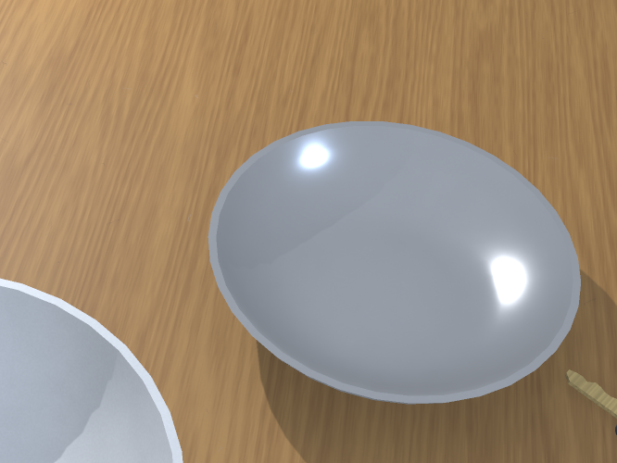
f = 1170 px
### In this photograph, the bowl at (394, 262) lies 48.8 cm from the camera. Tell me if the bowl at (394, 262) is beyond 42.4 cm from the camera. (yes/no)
Yes.

